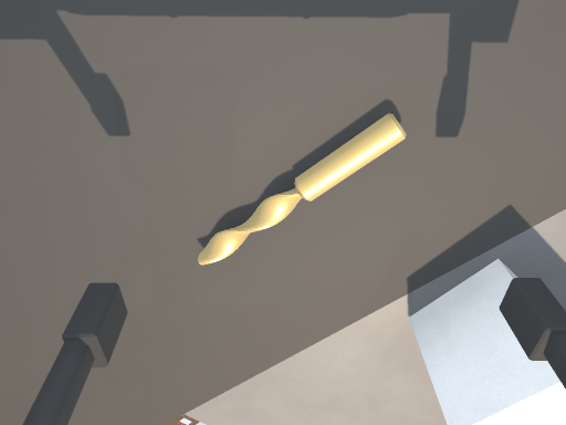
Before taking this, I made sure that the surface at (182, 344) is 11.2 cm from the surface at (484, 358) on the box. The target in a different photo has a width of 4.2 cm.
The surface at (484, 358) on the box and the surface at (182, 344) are 11.2 cm apart.
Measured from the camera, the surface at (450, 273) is 14.6 cm away.
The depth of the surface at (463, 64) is 10.6 cm.
